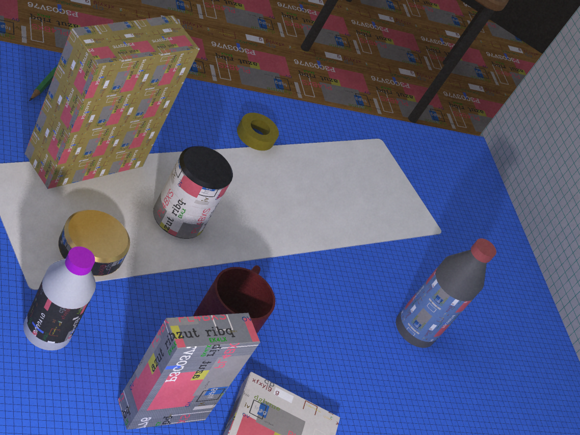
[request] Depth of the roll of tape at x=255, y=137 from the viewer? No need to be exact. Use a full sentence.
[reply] The depth of the roll of tape at x=255, y=137 is 162 cm.
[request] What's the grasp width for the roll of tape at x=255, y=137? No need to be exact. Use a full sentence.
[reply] Edge to edge, the roll of tape at x=255, y=137 spans 6 cm.
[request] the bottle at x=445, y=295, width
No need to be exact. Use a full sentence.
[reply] Measured across, the bottle at x=445, y=295 comes to 6 cm.
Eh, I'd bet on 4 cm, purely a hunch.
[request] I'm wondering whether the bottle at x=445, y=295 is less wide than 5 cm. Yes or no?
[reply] no
